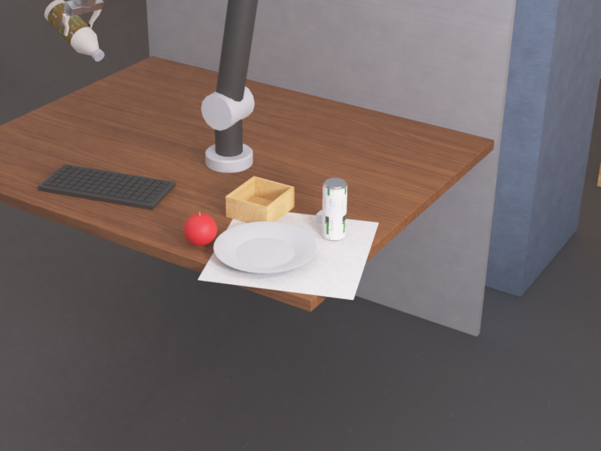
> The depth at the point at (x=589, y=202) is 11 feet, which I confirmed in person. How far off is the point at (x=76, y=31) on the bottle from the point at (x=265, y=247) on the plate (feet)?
around 2.4 feet
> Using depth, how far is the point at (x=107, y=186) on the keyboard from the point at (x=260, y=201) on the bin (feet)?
around 1 foot
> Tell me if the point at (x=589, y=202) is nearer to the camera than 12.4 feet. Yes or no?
yes
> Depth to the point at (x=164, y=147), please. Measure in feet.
around 7.9 feet
